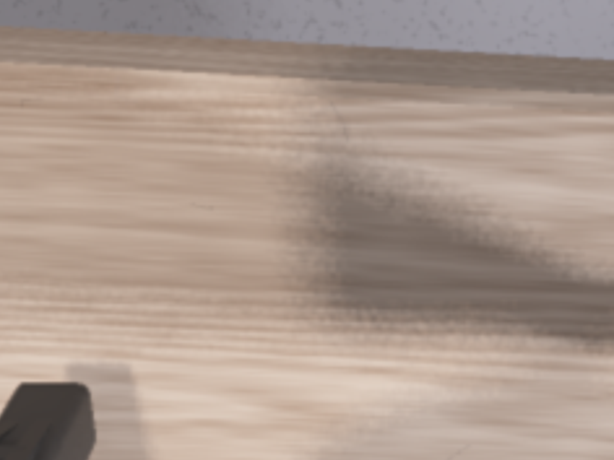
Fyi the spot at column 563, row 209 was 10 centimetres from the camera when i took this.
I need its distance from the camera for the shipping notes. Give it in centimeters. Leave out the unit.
10
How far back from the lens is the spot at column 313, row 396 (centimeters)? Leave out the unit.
11.1
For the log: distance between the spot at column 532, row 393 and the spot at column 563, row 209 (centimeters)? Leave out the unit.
2.4
